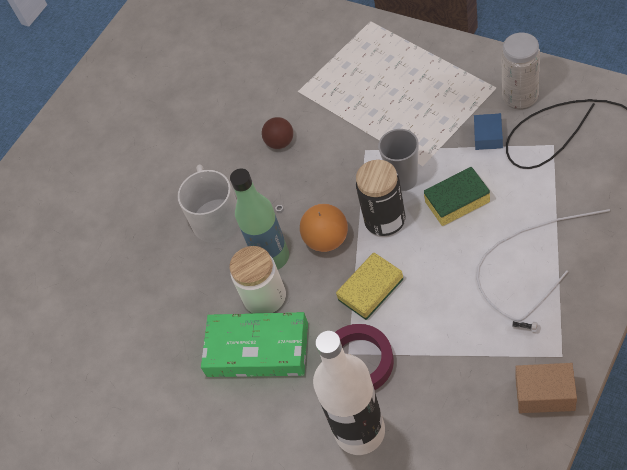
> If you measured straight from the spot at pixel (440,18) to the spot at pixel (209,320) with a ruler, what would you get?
roughly 1.7 meters
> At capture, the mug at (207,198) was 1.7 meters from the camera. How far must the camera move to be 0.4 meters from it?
1.3 meters
